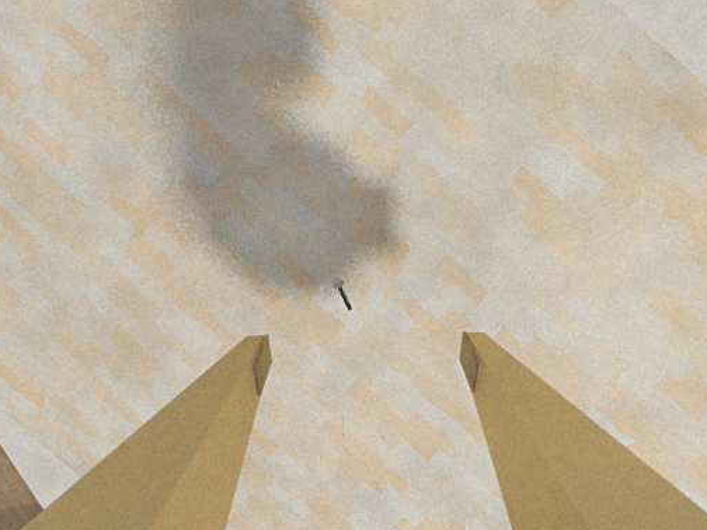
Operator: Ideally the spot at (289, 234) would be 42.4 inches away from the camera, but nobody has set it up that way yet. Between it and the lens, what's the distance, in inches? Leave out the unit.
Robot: 9.6
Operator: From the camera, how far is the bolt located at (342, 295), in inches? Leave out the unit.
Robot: 9.4
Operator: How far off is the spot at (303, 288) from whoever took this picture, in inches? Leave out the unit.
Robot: 9.7
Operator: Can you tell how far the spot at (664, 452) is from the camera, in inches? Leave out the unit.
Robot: 8.7
